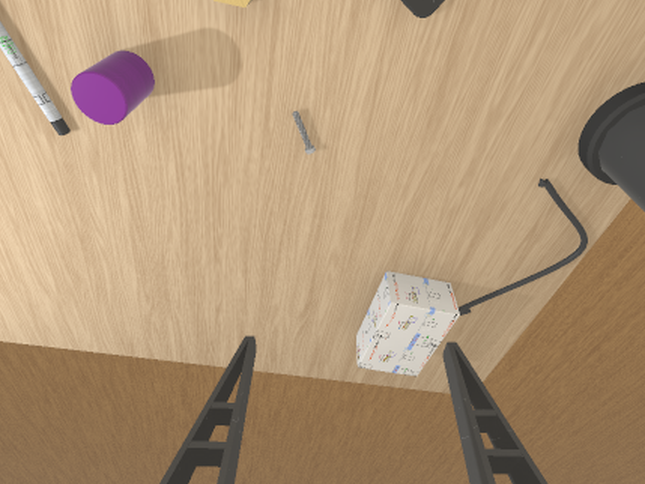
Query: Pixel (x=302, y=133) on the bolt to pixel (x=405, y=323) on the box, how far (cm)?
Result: 24.2 cm.
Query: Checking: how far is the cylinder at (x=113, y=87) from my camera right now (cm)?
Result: 28 cm.
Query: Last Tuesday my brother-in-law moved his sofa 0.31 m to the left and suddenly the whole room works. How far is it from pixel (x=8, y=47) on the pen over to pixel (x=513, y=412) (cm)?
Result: 260.8 cm.
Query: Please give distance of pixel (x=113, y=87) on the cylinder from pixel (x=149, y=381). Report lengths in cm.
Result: 218.7 cm.
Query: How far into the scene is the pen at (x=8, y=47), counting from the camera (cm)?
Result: 31 cm.
